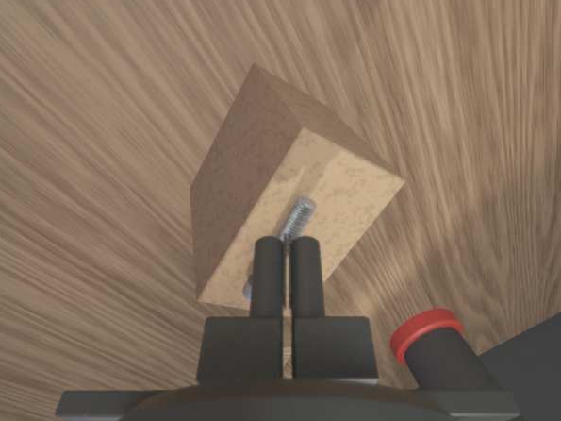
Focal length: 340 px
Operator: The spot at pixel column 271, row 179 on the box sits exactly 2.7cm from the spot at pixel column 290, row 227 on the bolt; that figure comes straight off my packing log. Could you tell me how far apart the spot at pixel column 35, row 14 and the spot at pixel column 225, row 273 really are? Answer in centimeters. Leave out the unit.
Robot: 20.5
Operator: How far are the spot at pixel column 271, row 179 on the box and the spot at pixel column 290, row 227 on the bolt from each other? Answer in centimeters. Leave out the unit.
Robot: 2.7
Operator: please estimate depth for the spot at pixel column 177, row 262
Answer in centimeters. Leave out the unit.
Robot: 36.5
